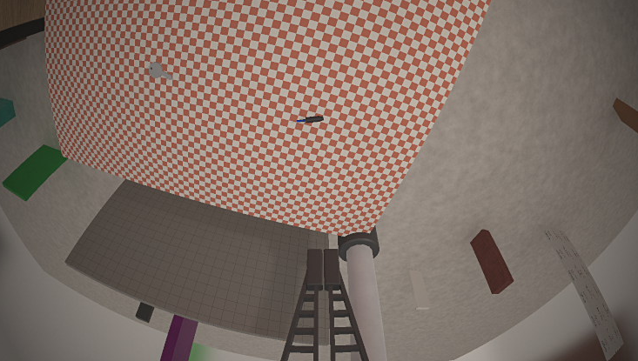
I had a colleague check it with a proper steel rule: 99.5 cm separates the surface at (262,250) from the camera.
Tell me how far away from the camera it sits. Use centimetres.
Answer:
99.5 cm.
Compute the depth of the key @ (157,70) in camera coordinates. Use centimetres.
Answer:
~41.6 cm.
